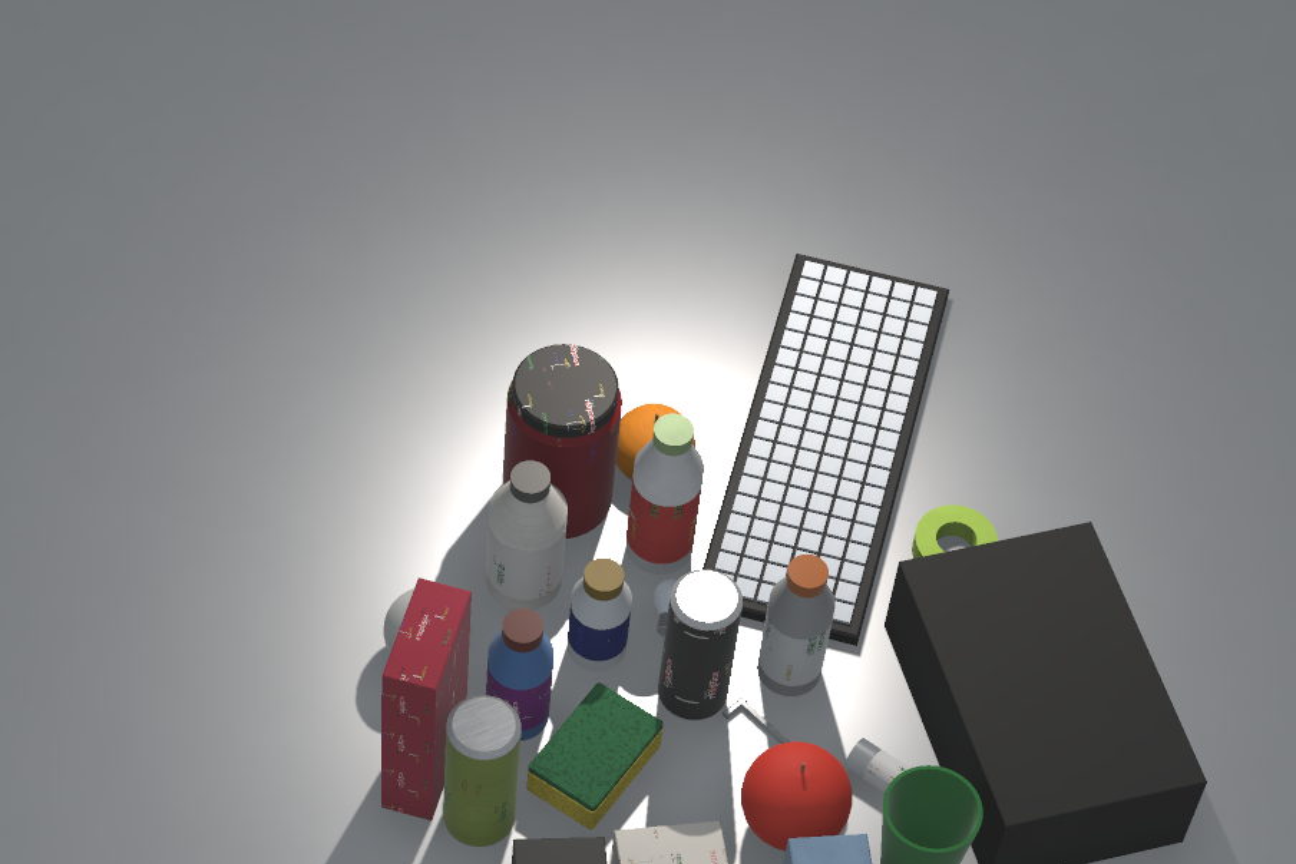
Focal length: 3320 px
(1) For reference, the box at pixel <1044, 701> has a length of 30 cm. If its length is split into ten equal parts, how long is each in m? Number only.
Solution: 0.03
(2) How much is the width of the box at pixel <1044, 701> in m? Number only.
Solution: 0.21
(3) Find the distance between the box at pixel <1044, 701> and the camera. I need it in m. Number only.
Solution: 2.89
